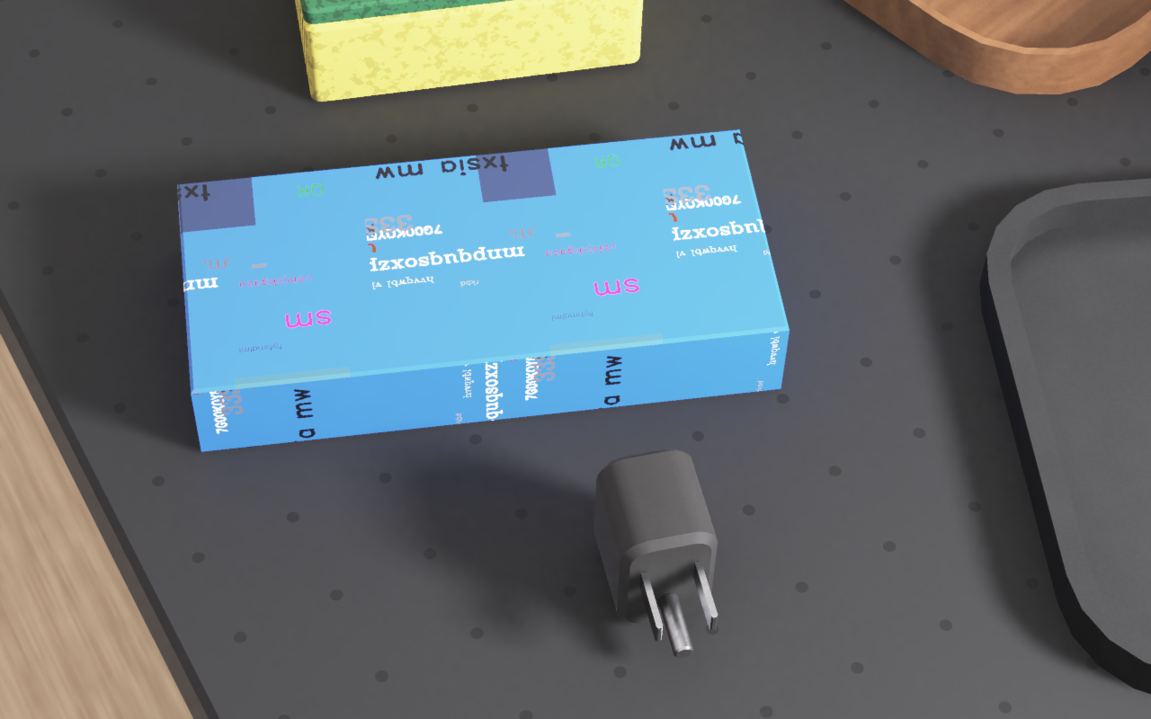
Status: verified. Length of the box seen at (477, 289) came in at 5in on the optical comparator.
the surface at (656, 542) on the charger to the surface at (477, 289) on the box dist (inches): 3
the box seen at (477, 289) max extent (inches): 5
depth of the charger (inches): 19
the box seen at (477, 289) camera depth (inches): 21
